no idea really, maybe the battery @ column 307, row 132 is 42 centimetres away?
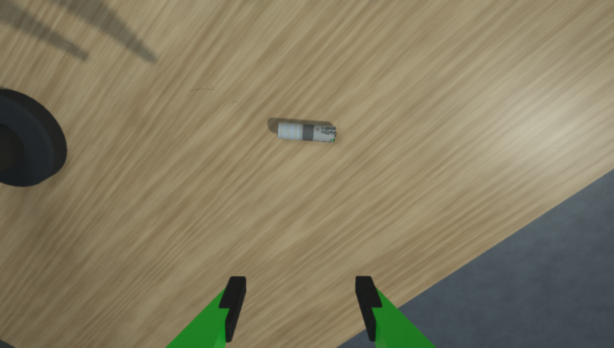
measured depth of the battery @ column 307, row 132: 29.2 centimetres
